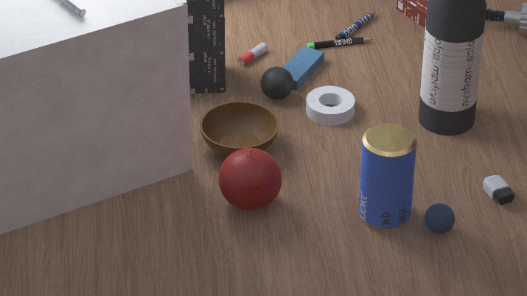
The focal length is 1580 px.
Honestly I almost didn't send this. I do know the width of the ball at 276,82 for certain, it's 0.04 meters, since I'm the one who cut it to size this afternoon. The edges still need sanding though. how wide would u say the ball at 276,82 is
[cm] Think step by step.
True size ≈ 4.0 cm (as stated)
No estimate is needed, so the answer is 4.0 cm.
